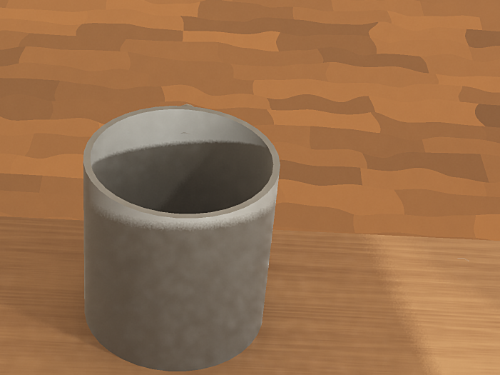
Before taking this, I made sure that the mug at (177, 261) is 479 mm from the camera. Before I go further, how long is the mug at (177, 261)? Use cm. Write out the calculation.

Depth ≈ 47.9 cm (given)
Edge pixels: (181, 105), (181, 371)
Apparent span = 371 - 105 = 266 px
Focal length ≈ 1170 px
Actual span = depth · apparent span / focal length = 47.9 · 266 / 1170 = 10.9 cm
